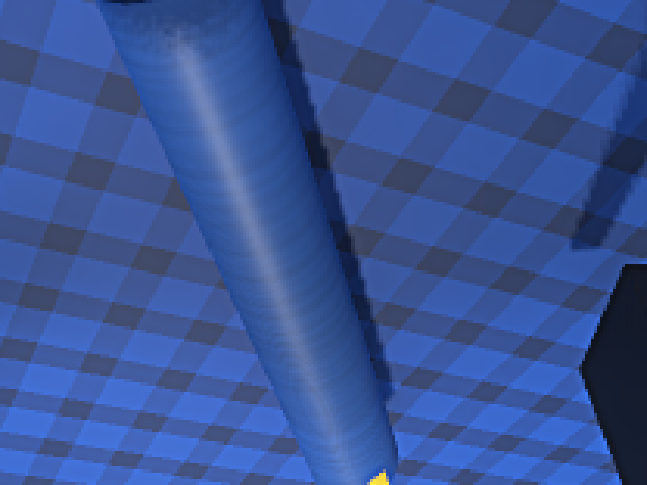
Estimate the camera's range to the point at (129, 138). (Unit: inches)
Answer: ~4.6 inches
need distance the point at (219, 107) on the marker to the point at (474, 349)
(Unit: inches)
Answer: ~3.3 inches
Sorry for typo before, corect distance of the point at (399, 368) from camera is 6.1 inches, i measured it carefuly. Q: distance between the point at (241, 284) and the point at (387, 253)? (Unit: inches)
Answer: ~1.1 inches
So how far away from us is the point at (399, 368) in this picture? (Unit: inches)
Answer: 6.1 inches
